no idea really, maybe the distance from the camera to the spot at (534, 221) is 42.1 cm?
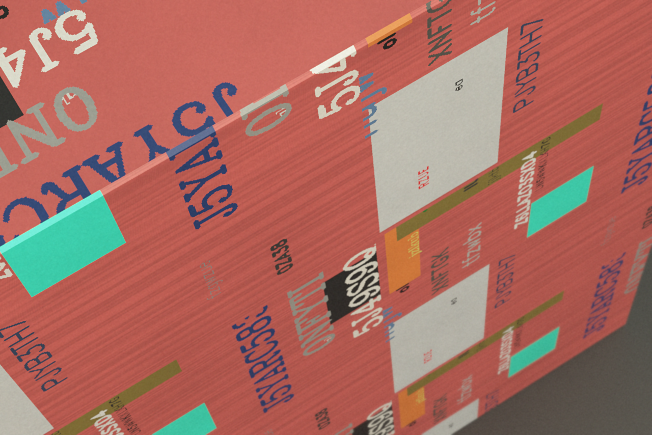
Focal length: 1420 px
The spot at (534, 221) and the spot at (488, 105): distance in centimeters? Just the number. 7.9
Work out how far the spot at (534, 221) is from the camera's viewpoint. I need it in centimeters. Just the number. 36.6
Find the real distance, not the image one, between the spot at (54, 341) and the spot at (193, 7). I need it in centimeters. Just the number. 6.9
